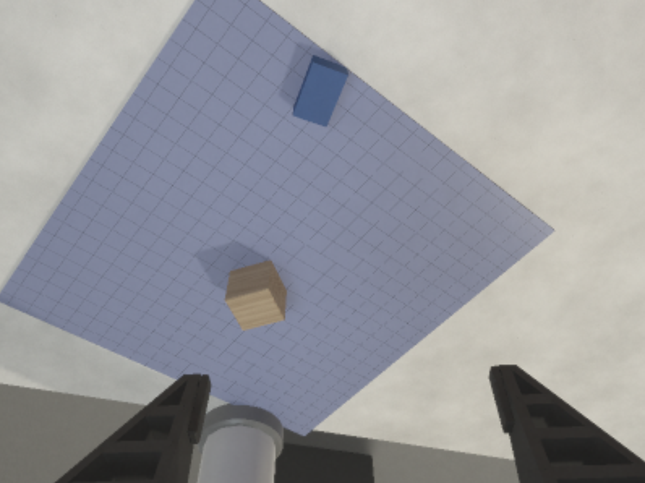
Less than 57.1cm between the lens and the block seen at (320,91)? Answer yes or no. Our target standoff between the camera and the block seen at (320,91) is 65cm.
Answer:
yes
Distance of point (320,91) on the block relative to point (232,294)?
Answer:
18.6cm
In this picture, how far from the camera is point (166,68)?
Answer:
40.3cm
